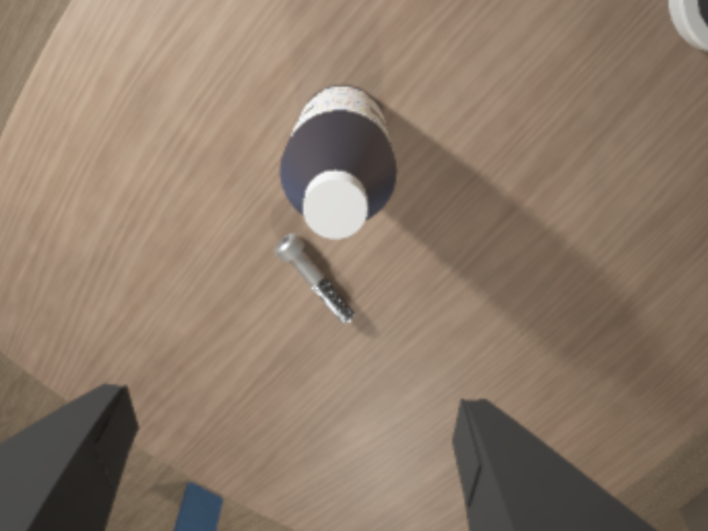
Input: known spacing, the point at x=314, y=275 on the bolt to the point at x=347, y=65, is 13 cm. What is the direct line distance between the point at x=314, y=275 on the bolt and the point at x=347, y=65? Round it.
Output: The stated value is 13 cm.
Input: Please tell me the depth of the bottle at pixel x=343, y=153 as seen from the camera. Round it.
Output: The camera is 19 cm from the bottle at pixel x=343, y=153.
